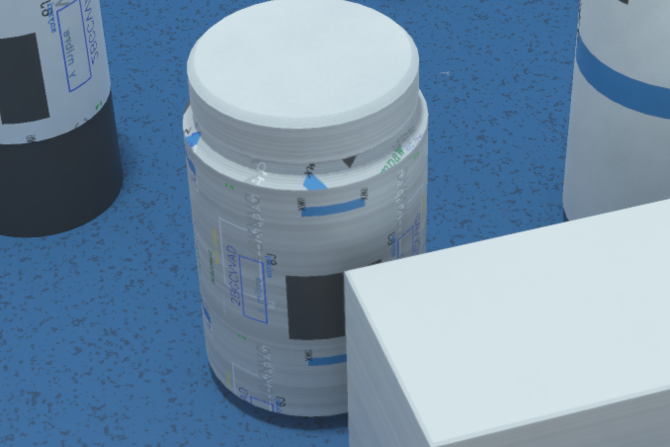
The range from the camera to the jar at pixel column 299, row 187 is 0.427 meters.
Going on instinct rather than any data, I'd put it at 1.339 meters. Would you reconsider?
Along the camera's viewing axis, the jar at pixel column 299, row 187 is 0.427 meters out.
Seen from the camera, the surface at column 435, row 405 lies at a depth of 0.394 meters.
